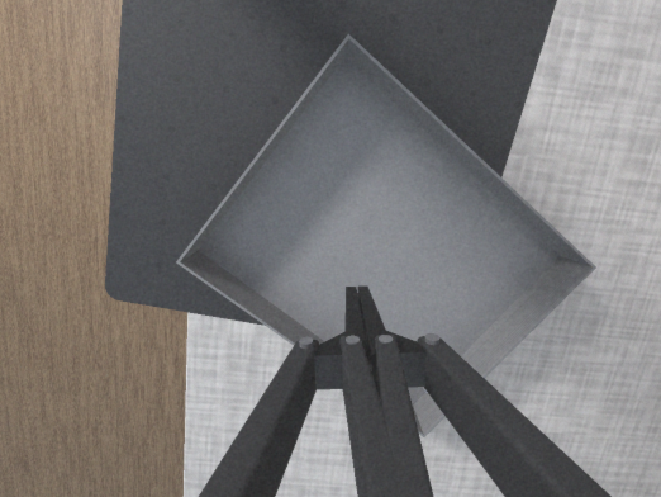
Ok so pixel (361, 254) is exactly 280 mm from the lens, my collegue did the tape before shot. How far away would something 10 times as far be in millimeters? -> That comes to 2800 mm.
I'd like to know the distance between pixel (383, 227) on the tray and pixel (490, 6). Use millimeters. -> Straight line: 196 mm.
